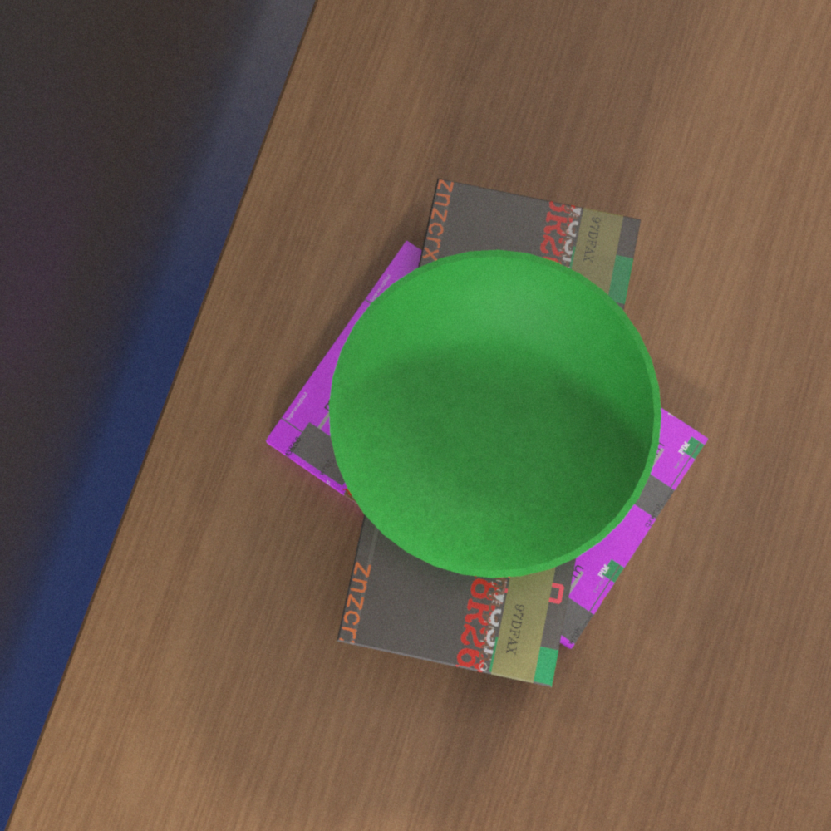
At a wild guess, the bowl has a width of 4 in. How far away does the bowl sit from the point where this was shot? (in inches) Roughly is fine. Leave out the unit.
24
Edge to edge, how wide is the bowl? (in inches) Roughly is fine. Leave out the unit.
5
